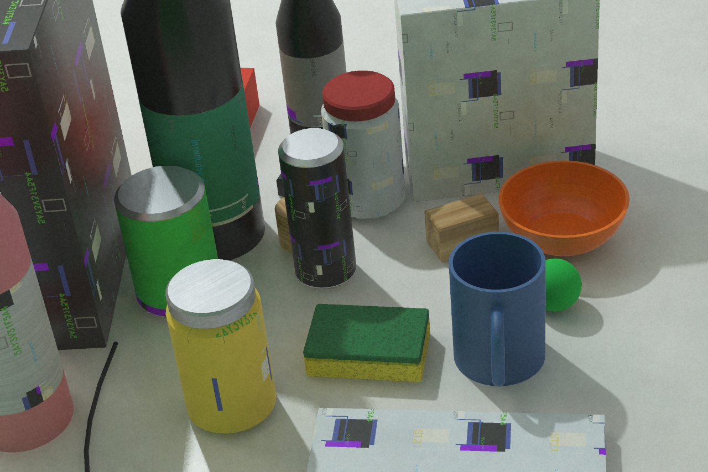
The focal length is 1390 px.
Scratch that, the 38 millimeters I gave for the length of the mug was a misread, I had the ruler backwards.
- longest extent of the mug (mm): 123
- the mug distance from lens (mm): 1012
